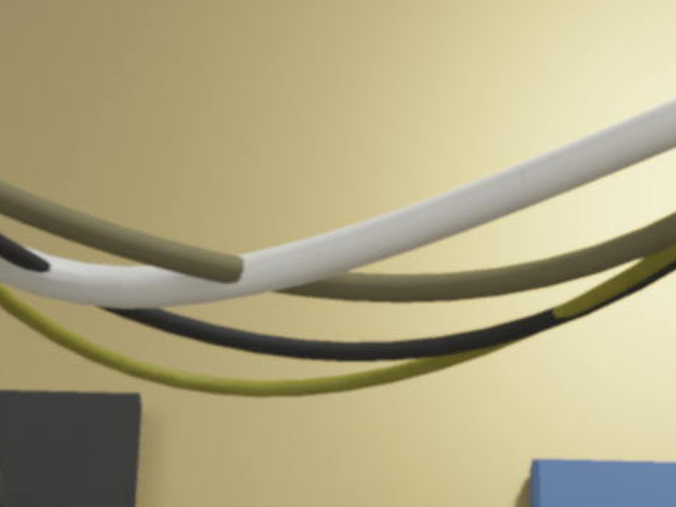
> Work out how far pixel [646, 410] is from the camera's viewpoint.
29.4 inches
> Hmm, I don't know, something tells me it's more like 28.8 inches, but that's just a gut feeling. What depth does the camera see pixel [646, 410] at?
29.4 inches
